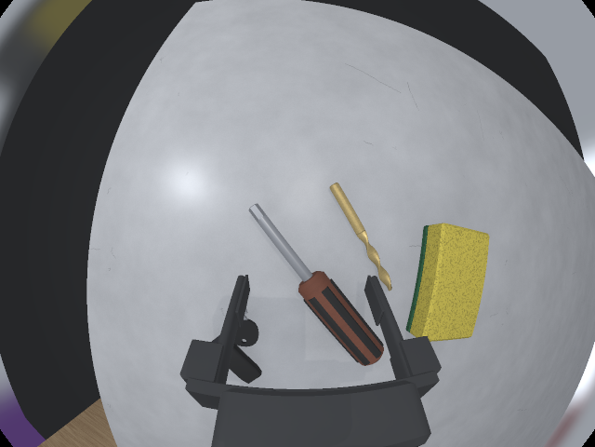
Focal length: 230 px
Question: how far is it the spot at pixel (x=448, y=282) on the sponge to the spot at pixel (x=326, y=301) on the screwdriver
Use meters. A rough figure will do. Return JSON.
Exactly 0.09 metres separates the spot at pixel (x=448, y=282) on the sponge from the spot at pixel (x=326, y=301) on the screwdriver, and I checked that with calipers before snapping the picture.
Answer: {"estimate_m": 0.09}

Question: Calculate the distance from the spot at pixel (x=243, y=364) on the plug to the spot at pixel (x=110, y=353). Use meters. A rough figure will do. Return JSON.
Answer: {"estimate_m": 0.15}

